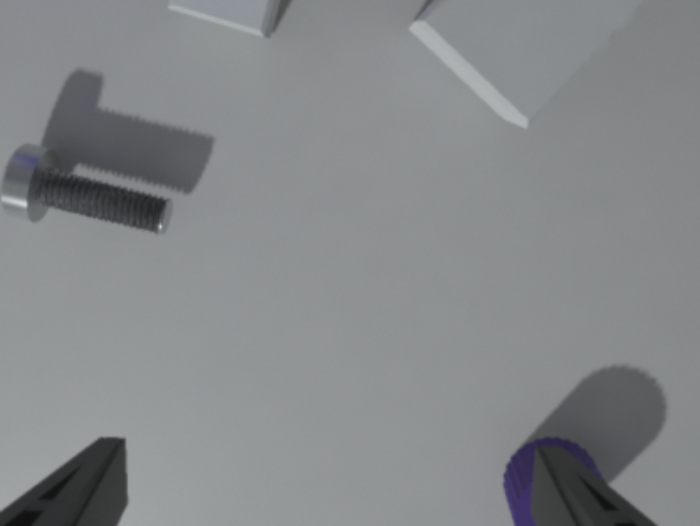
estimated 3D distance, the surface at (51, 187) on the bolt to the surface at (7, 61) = 1.4 inches
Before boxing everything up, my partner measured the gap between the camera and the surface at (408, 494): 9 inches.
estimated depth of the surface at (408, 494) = 9 inches
